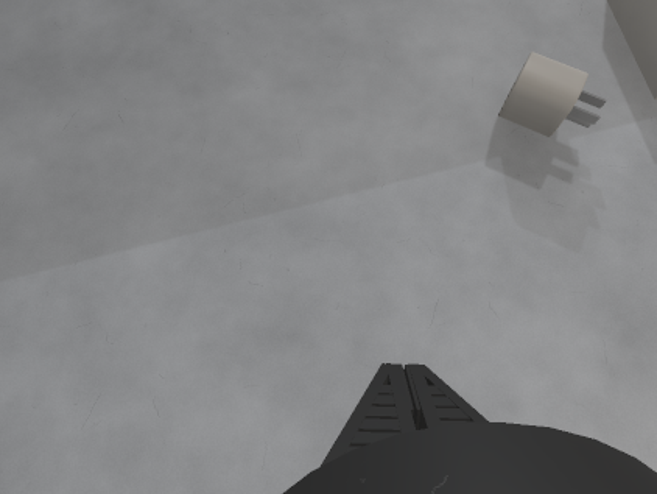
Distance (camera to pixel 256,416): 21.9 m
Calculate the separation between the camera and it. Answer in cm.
Roughly 21.9 centimetres. The 21.9 m figure must have the wrong number or unit.
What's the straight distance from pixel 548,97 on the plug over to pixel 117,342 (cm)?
approx 26.4 centimetres
